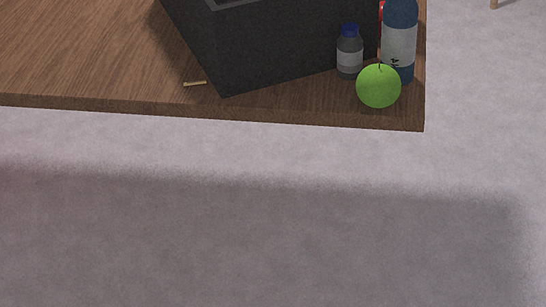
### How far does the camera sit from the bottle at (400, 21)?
1.3 m.

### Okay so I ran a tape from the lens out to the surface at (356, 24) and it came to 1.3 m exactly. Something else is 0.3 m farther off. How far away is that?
1.6 m.

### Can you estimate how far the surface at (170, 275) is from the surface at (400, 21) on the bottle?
1 m.

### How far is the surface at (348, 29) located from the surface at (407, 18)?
0.1 m.

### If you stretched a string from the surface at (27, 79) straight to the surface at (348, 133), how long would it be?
1.2 m.

